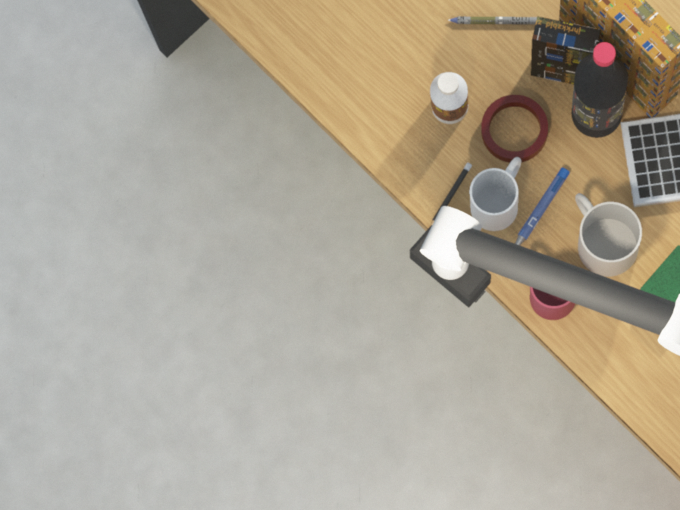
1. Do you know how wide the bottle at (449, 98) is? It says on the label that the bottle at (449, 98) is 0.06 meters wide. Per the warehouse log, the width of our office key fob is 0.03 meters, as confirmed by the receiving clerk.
0.06 meters.
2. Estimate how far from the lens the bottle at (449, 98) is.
4.1 meters.
